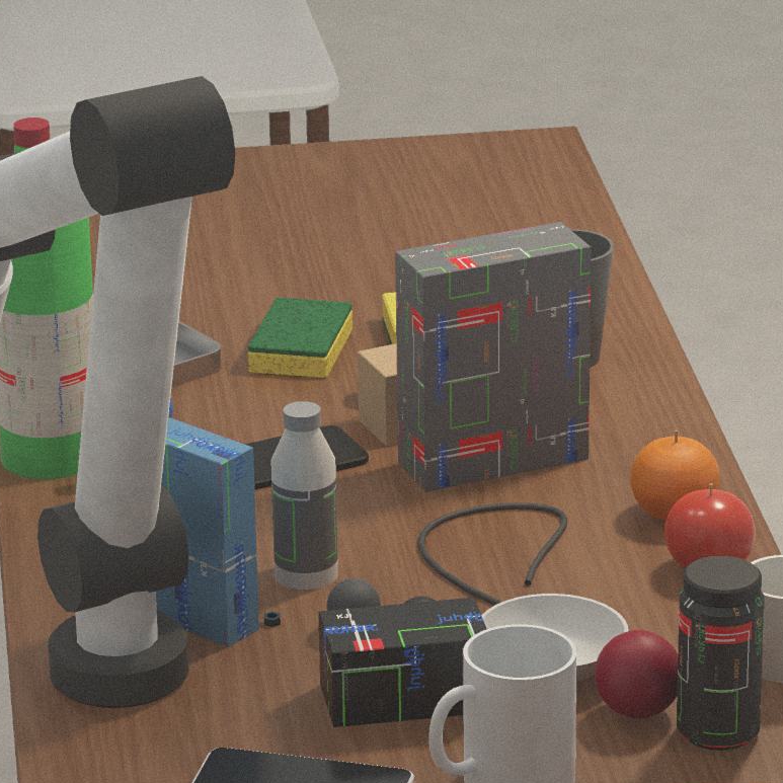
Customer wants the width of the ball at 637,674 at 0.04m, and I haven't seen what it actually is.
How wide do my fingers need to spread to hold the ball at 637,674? Something like 0.06m.
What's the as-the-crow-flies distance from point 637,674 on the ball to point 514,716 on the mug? Close to 0.15m.
